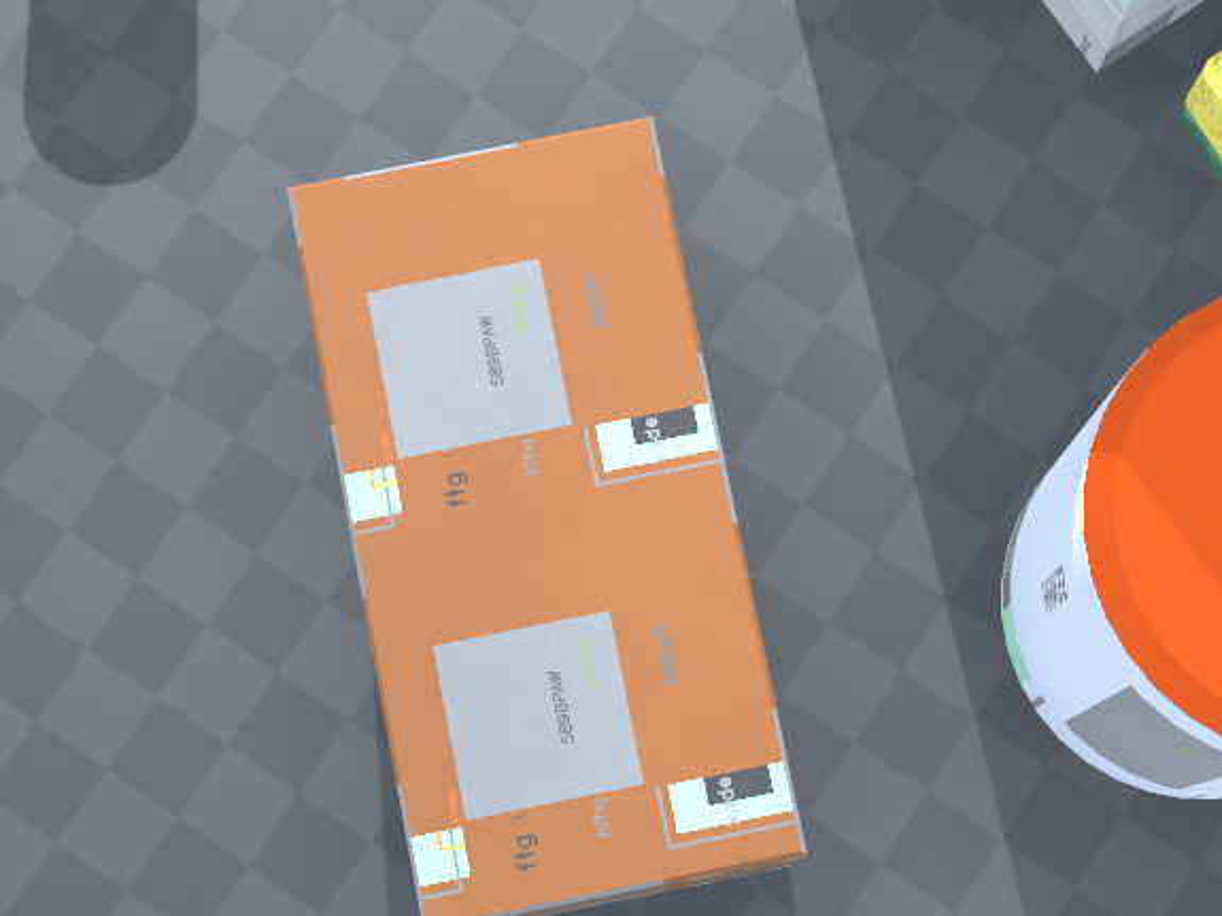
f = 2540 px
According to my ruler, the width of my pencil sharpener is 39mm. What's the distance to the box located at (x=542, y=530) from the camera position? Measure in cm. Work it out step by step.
True size: about 6.0 cm
Endpoints: (359, 563), (729, 489)
Apparent size = sqrt((729 - 359)^2 + (563 - 489)^2) = 377 px
Distance from the camera = focal length * true size / apparent size = 2540 * 6.0 / 377 = 40.4 cm
